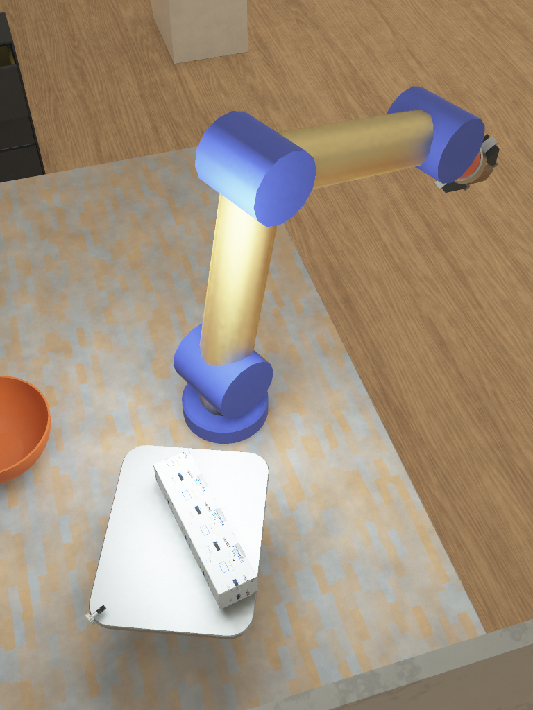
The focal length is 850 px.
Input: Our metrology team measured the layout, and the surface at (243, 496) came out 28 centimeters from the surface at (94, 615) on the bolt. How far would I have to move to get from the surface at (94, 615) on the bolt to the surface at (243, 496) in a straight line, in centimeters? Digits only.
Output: 28
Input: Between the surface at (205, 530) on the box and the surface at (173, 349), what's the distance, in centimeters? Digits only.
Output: 56.2
